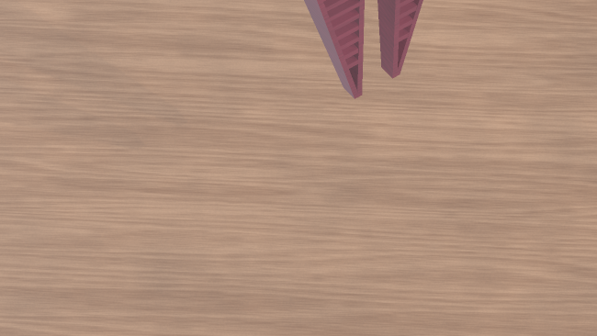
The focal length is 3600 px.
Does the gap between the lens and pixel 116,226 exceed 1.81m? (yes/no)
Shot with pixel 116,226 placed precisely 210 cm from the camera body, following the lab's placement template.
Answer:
yes
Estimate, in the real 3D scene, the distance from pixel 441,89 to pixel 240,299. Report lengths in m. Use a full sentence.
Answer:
A straight line from pixel 441,89 to pixel 240,299 would be 0.21m long.
